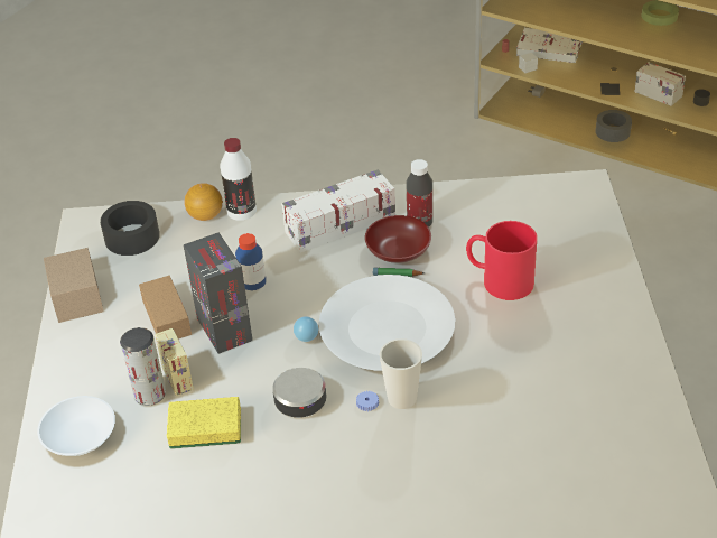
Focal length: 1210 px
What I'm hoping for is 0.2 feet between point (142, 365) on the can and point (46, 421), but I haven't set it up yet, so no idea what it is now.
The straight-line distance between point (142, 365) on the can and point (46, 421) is 0.6 feet.
